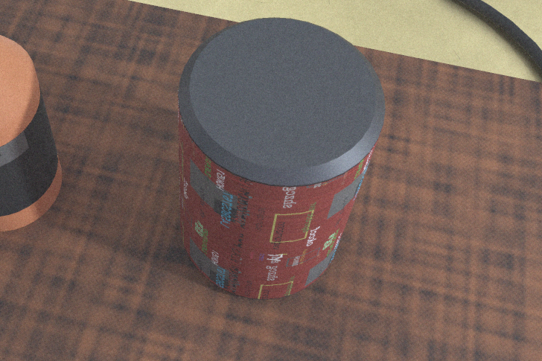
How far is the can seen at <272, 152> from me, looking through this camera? Approximately 250 mm.
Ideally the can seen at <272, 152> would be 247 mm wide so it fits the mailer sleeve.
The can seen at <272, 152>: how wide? Approximately 70 mm.
